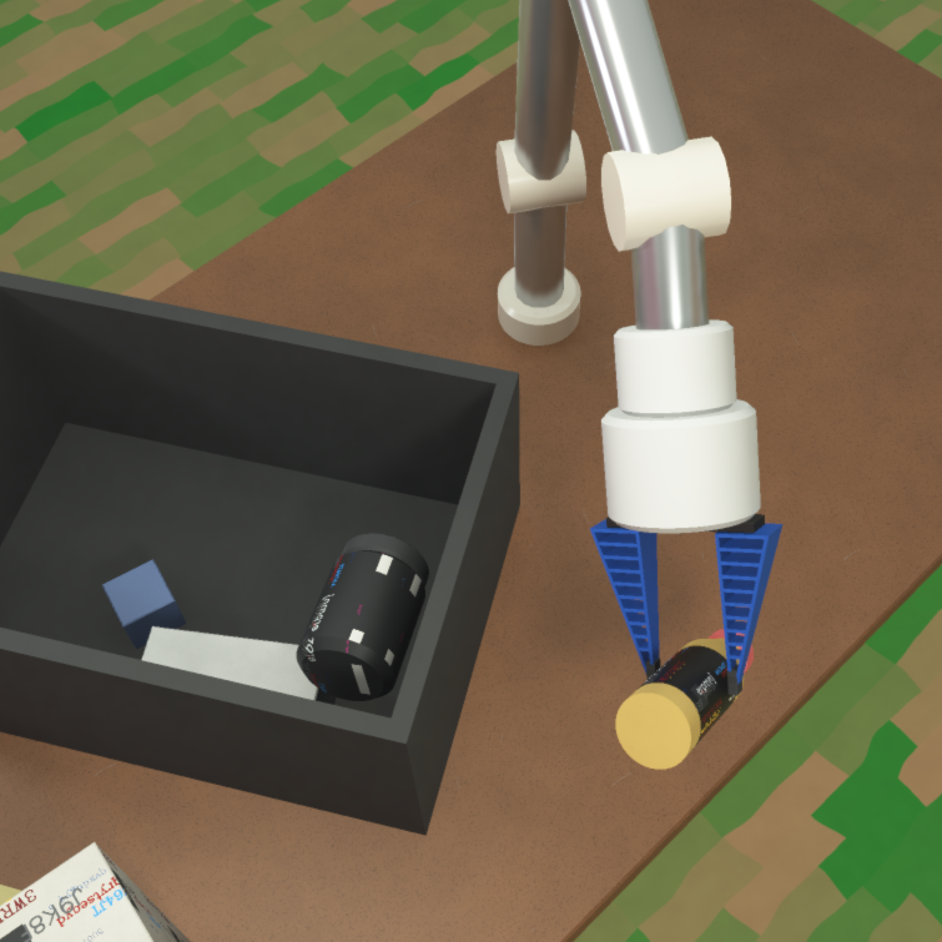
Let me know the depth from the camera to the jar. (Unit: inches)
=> 31.6in
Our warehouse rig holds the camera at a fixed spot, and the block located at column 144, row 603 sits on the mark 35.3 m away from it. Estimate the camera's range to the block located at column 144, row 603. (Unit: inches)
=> 35.3 m can't be right. It looks like about 35.3in.
